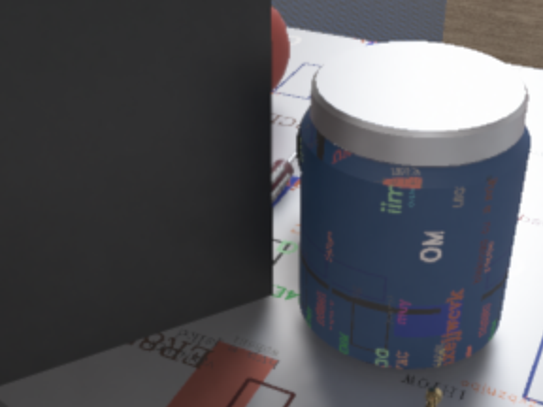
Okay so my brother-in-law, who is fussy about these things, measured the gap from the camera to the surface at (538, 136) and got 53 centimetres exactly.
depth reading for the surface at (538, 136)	53 centimetres
